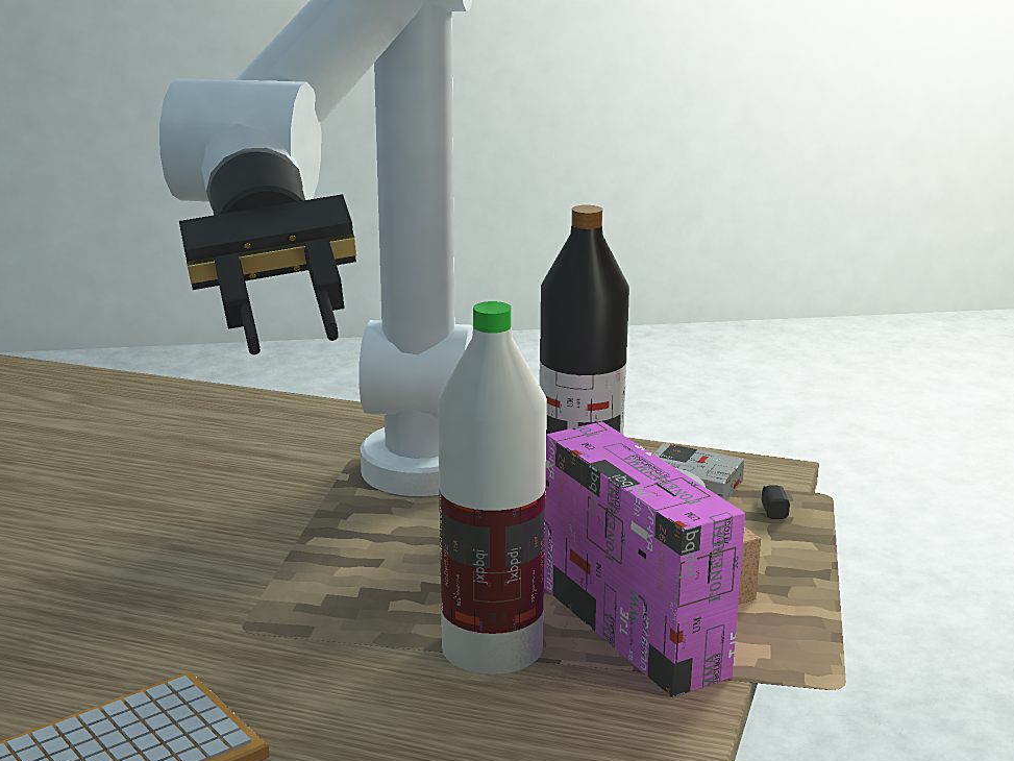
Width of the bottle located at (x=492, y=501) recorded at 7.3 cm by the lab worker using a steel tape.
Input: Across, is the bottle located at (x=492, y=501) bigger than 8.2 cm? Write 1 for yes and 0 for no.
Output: 0
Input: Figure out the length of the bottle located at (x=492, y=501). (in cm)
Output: 27.2
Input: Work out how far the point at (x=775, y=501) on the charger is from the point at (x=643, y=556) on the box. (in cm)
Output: 28.6
